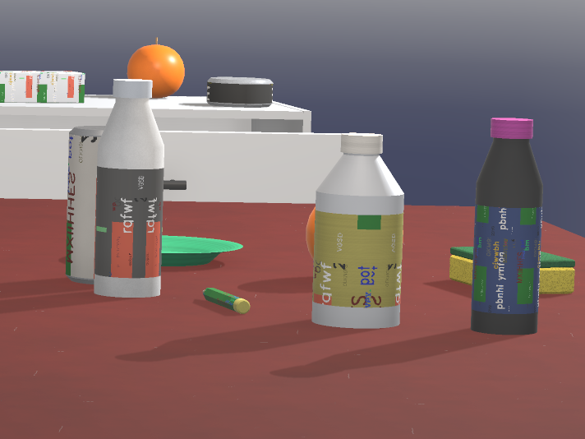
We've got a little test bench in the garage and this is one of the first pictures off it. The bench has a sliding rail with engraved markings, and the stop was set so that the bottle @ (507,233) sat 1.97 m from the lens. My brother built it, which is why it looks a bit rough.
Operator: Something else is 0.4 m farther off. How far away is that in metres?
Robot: 2.37
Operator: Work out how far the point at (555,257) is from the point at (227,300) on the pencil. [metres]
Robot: 0.32
